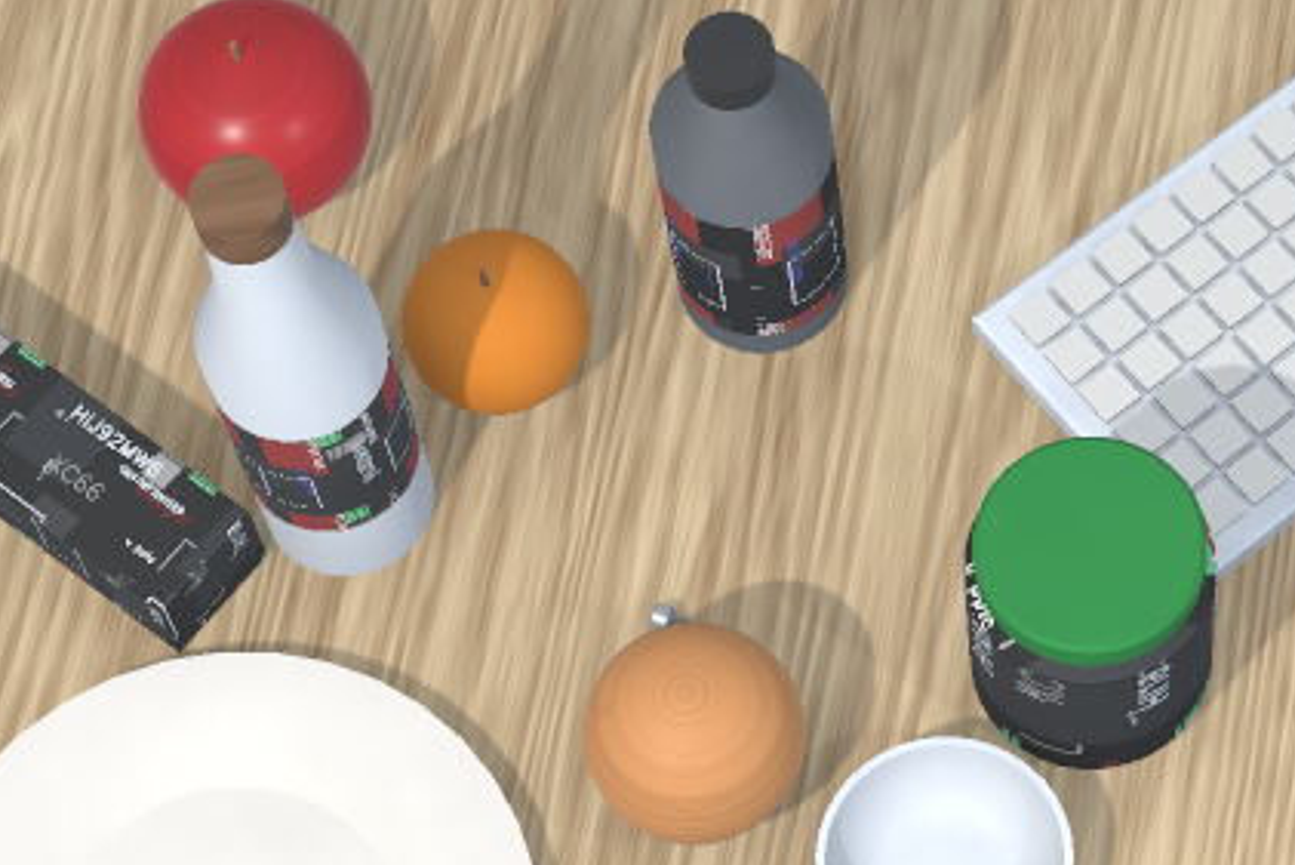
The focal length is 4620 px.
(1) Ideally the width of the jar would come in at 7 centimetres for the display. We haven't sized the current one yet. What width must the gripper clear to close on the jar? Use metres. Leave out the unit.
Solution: 0.08
